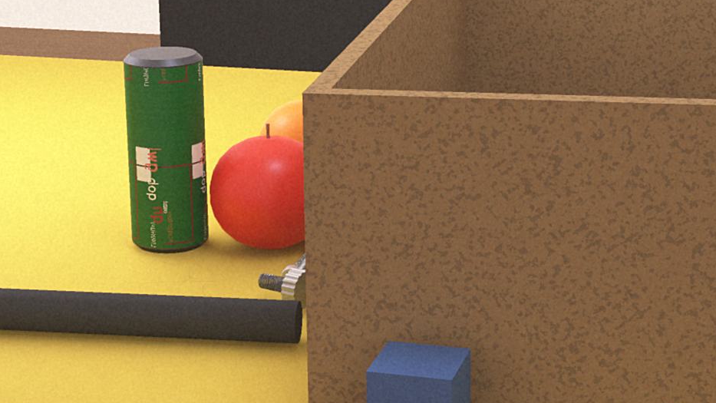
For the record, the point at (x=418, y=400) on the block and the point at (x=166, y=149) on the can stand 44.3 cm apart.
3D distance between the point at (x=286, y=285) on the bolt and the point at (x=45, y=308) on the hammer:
17.9 cm
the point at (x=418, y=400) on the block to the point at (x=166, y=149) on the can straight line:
44.3 cm
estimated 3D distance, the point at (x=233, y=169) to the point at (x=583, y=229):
42.5 cm
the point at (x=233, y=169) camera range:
137.2 cm
